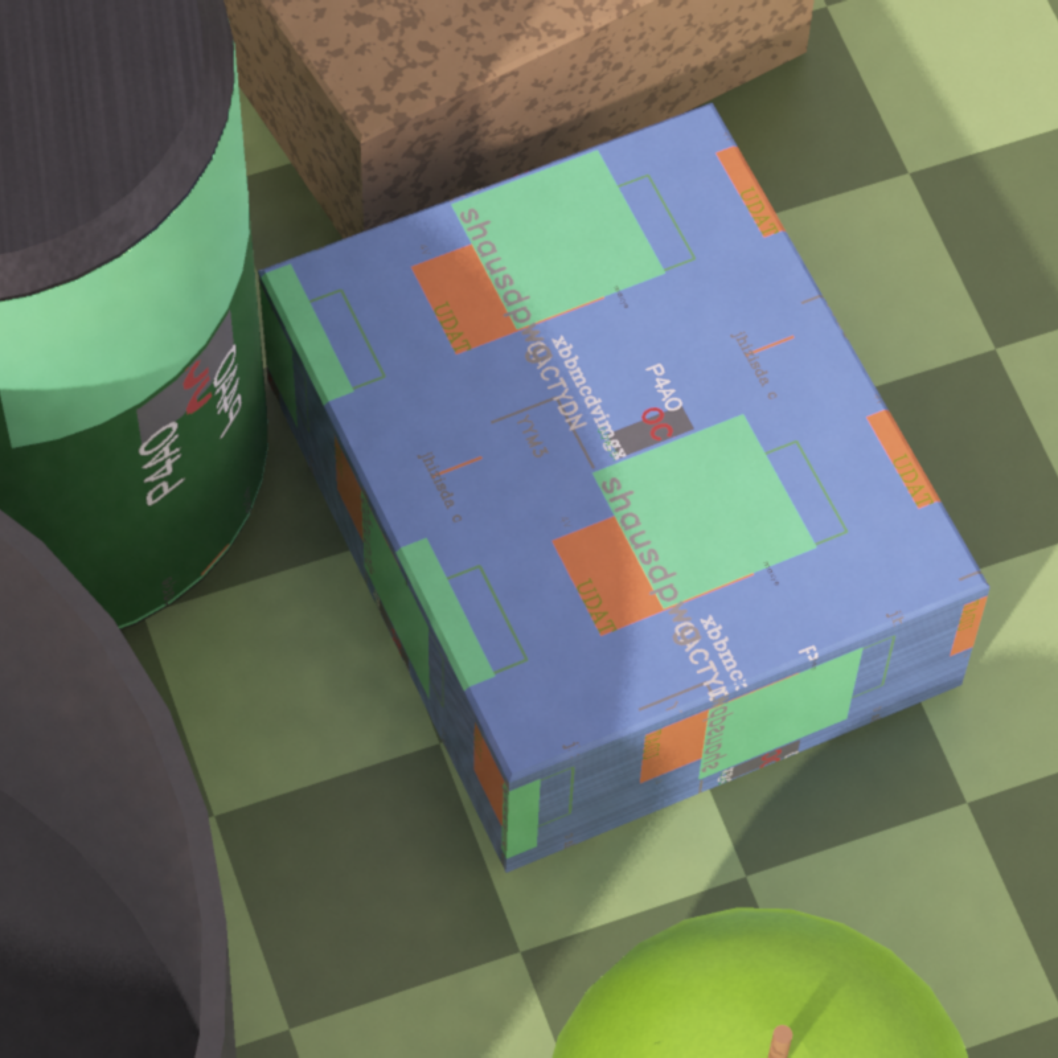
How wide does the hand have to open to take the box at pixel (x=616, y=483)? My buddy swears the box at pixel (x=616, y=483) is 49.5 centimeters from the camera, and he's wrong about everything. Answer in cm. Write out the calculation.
Depth ≈ 55.5 cm
Endpoints: (371, 593), (857, 358)
Size in pixels = √((857 - 371)² + (593 - 358)²) = 540 px
Focal length ≈ 3630 px
Real size = depth · size in pixels / focal length = 55.5 · 540 / 3630 = 8.3 cm
